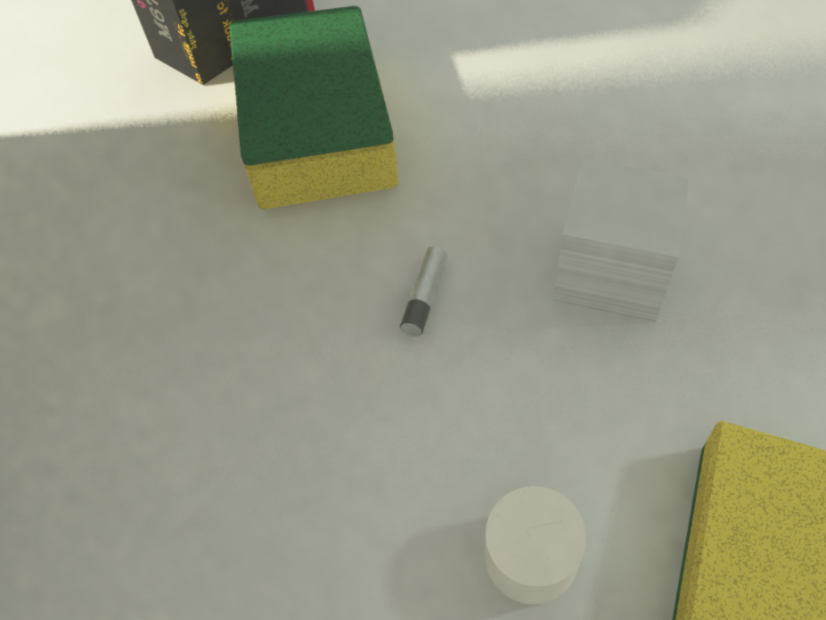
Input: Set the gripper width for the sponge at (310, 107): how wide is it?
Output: 2.7 inches
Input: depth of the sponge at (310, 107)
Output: 14.3 inches
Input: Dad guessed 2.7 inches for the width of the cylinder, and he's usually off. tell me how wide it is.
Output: 1.3 inches
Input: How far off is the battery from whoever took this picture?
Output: 13.1 inches
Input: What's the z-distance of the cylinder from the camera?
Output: 10 inches
